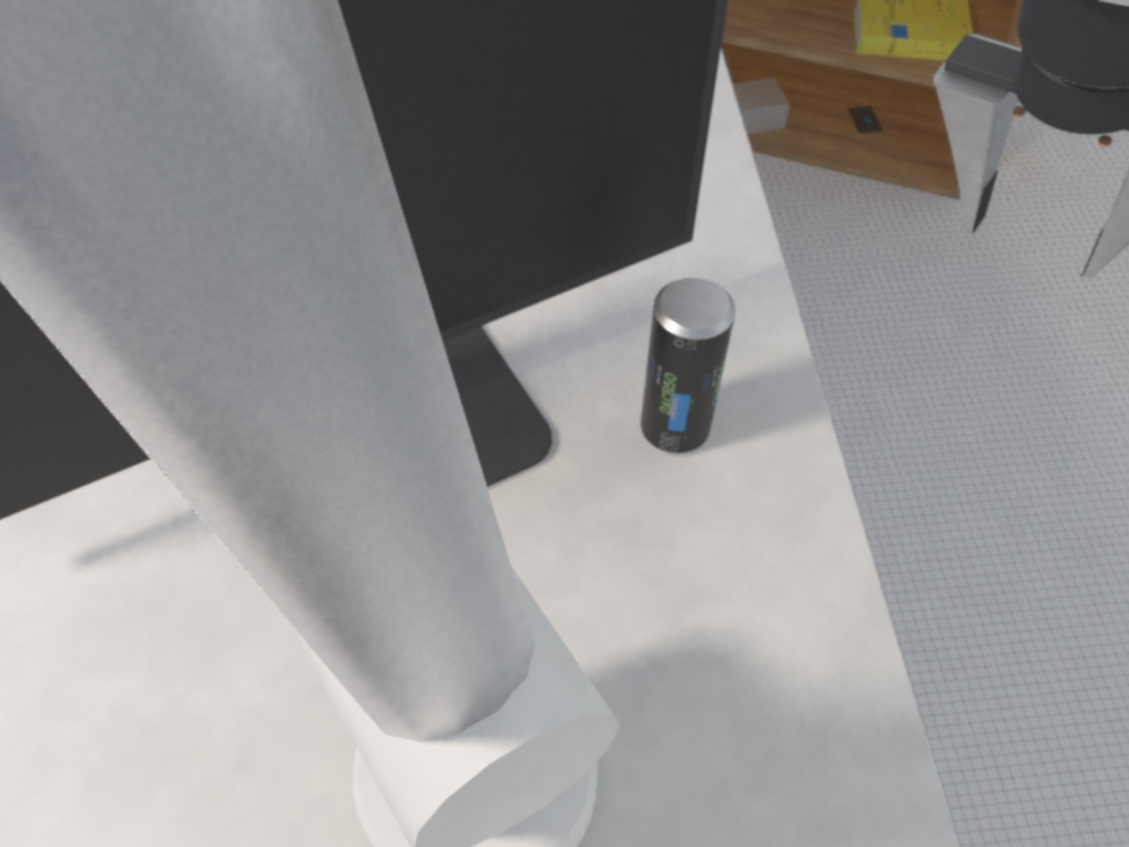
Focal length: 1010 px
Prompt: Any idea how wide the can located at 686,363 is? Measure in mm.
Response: Roughly 51 mm

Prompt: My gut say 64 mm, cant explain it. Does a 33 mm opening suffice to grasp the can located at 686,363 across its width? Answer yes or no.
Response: No

